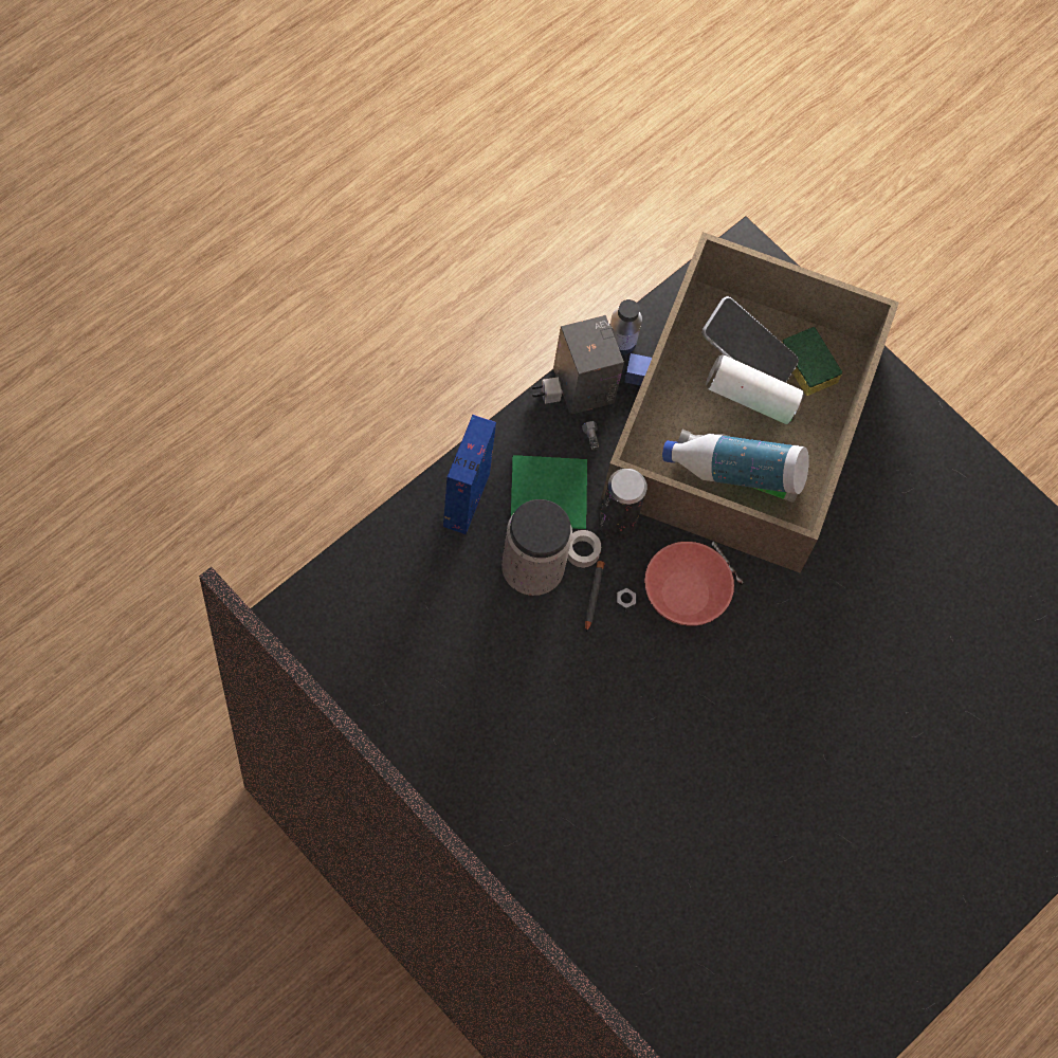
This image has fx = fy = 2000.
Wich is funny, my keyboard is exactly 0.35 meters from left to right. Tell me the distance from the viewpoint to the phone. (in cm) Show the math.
Actual span ~ 14.8 cm
Opposite edges: (713, 314), (788, 378)
Apparent span = sqrt((788 - 713)**2 + (378 - 314)**2) = 99 px
Depth = focal length * actual span / apparent span = 2000 * 14.8 / 99 = 299.0 cm
